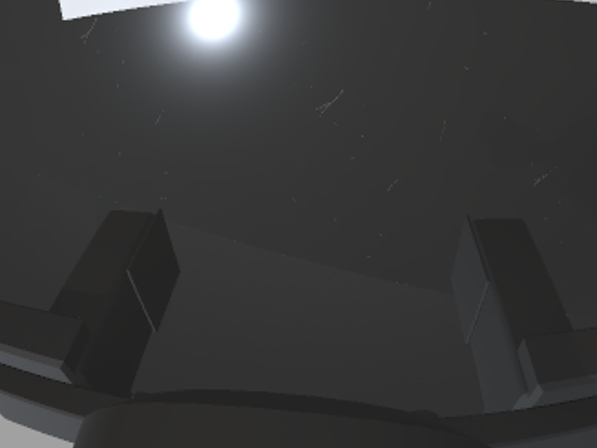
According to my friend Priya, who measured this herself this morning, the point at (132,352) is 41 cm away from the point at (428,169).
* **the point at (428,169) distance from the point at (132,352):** 41 cm.
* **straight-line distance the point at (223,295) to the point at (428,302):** 90.1 cm.
